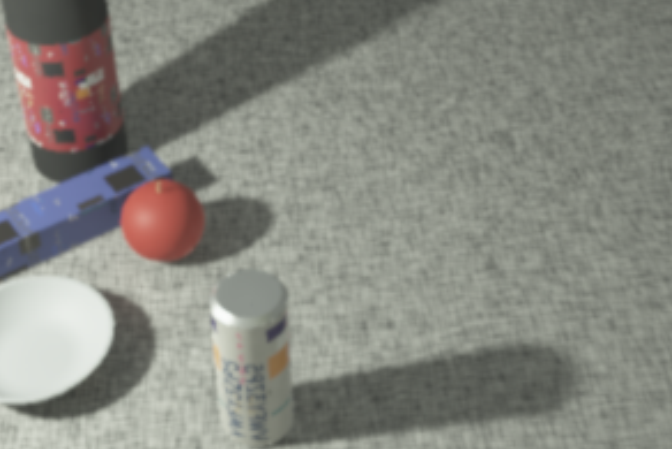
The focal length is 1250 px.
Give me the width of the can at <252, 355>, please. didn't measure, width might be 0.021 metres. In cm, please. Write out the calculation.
Distance ≈ 85.4 cm
Opposite edges: (218, 361), (289, 354)
Size in the image = √((289 − 218)² + (361 − 354)²) = 71 px
Actual size = distance × size in the image / focal length = 85.4 × 71 / 1250 = 4.9 cm
